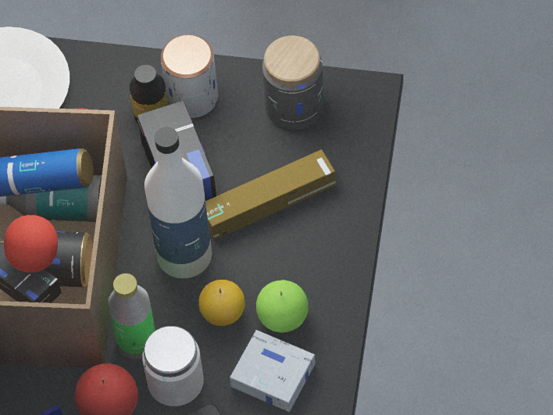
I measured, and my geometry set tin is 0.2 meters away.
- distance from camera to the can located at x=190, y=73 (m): 3
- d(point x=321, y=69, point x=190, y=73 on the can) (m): 0.18
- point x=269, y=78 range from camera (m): 2.99
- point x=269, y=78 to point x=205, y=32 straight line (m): 1.04
